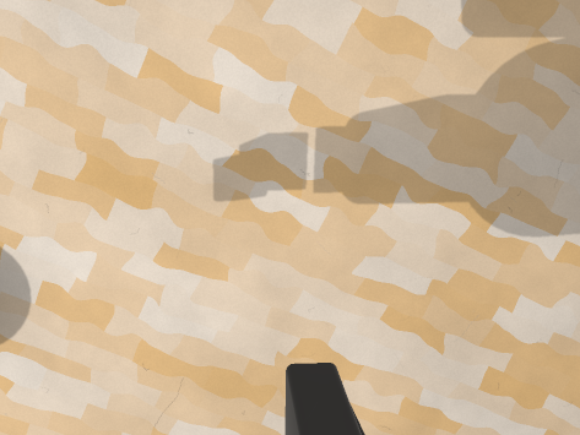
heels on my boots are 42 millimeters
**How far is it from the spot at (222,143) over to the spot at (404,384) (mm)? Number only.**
152

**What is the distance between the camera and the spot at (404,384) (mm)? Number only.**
267

